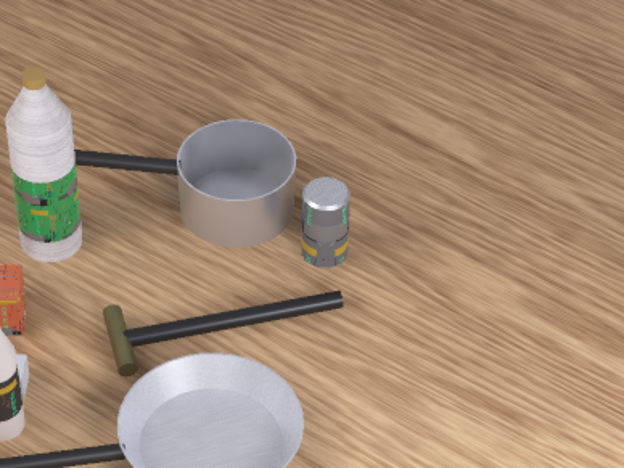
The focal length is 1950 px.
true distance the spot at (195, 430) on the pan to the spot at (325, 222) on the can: 0.4m
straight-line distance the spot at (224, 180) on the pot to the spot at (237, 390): 0.4m
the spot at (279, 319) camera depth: 2.7m
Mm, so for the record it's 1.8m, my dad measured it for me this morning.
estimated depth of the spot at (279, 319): 1.8m
